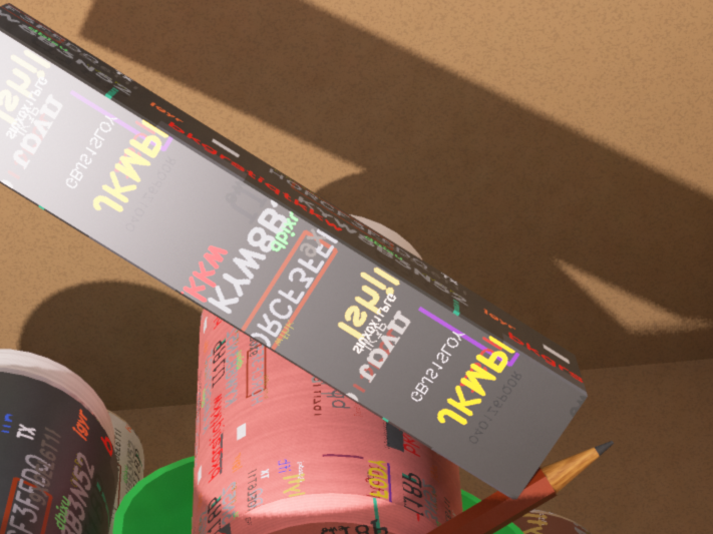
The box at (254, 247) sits 0.605 meters from the camera.
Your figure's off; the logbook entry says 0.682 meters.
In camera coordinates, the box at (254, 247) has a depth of 0.682 meters.
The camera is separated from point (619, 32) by 0.862 meters.
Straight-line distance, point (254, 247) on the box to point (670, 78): 0.265 meters.
